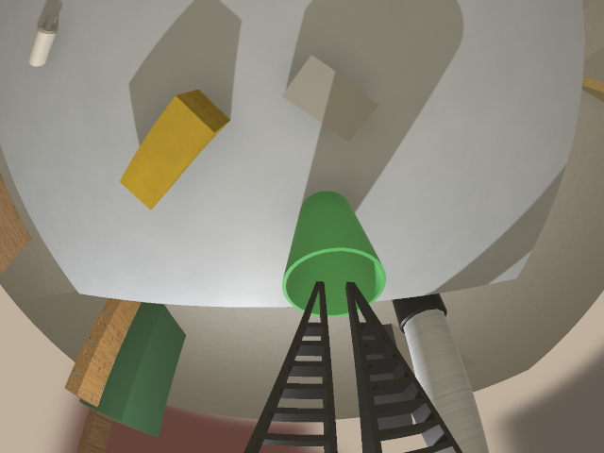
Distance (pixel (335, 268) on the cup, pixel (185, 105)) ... 20.5 cm.
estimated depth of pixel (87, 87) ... 18.2 cm.
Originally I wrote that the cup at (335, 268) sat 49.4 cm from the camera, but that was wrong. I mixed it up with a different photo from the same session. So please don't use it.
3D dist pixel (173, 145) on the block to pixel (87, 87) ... 16.3 cm.
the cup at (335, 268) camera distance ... 25.4 cm.
